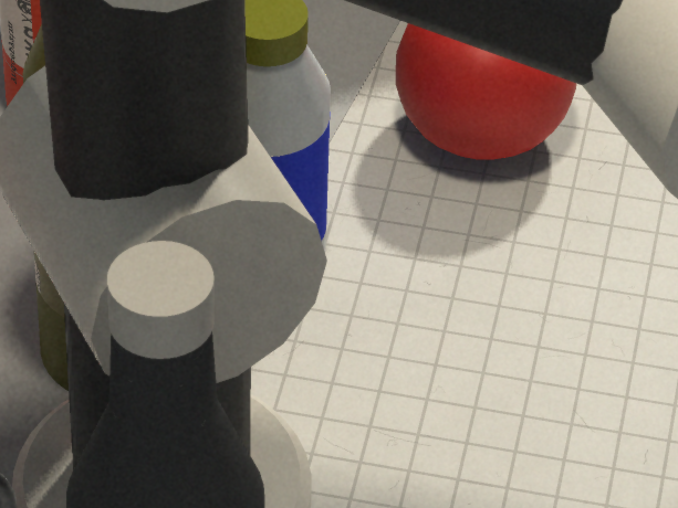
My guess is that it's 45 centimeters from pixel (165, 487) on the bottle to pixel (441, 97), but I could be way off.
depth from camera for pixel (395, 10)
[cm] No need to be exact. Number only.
82
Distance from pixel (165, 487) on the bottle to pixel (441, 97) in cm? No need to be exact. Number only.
34
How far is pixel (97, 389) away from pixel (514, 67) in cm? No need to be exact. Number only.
27
